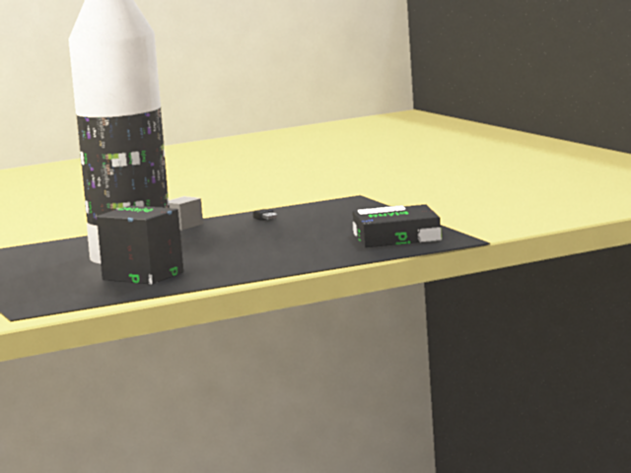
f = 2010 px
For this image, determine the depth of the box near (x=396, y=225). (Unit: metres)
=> Depth: 2.07 m.
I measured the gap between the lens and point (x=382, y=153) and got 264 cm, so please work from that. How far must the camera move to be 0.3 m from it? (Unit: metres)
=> That would be 2.34 m.
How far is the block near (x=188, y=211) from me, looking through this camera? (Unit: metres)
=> Depth: 2.23 m.
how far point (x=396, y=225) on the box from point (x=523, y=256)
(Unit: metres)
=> I get 0.14 m.
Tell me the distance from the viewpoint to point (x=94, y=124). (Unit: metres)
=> The camera is 2.05 m from point (x=94, y=124).
